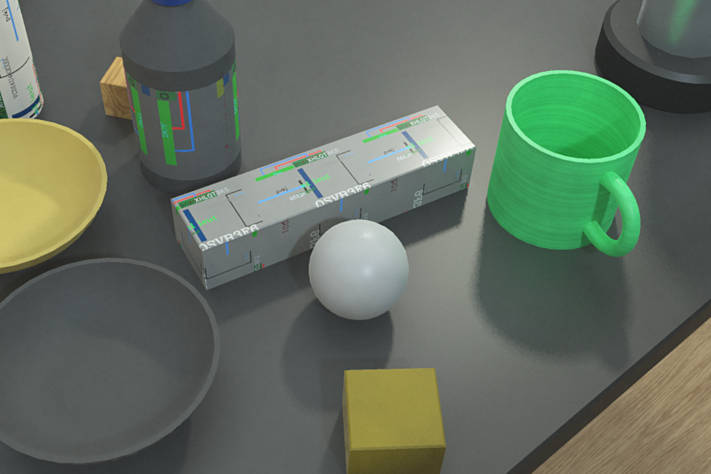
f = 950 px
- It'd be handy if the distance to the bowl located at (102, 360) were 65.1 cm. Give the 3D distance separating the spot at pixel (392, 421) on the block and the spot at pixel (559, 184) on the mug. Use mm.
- 179 mm.
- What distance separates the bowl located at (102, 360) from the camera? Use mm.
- 518 mm.
